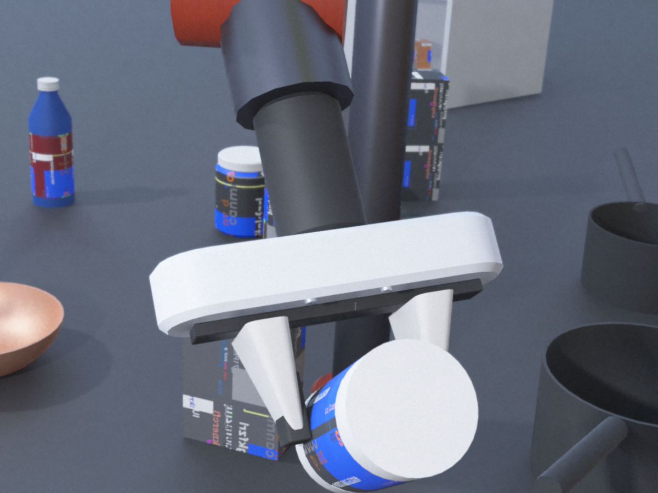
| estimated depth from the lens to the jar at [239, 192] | 148.2 cm |
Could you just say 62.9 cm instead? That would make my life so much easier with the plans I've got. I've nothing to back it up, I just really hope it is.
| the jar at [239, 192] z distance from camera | 148.2 cm |
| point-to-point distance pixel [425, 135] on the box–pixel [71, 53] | 121.9 cm |
